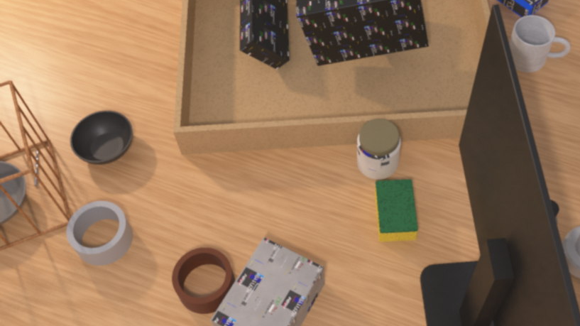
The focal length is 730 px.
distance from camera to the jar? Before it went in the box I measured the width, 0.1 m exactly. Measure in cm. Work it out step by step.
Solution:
True size = 10.0 cm (your figure)
Edges: (357, 149), (400, 149)
Size in the image = 400 - 357 = 43 px
Distance = focal length * true size / size in the image = 730 * 10.0 / 43 = 169.8 cm
